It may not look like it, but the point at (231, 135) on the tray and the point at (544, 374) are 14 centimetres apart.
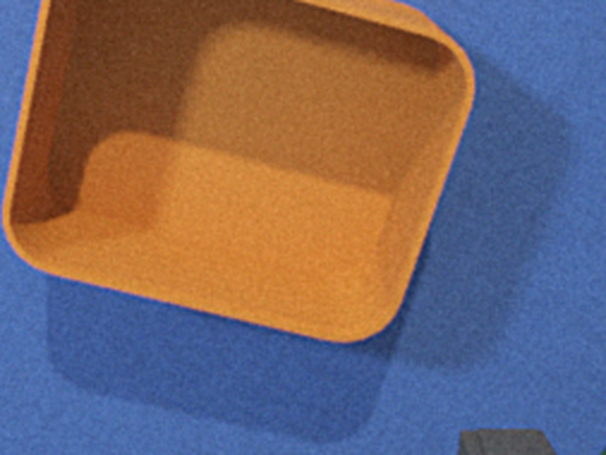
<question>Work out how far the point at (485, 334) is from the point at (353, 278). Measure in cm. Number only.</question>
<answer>5.5</answer>
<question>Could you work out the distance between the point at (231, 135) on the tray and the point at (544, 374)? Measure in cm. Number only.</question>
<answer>14</answer>
